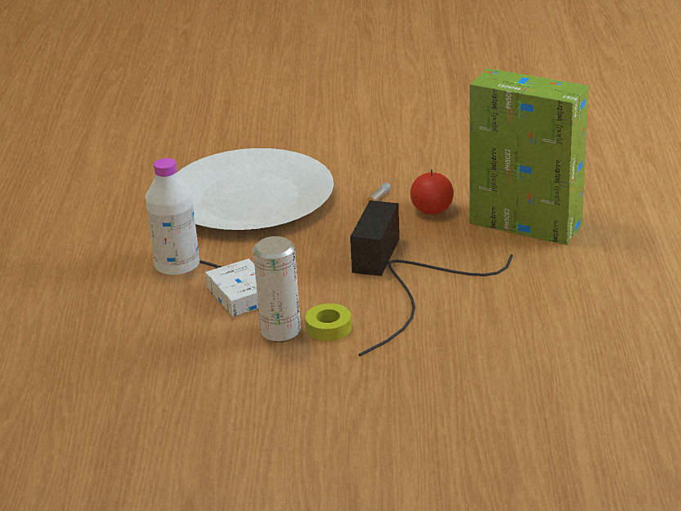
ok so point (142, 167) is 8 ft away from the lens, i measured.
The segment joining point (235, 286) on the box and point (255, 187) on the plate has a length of 1 ft.
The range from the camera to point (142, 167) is 8 ft.
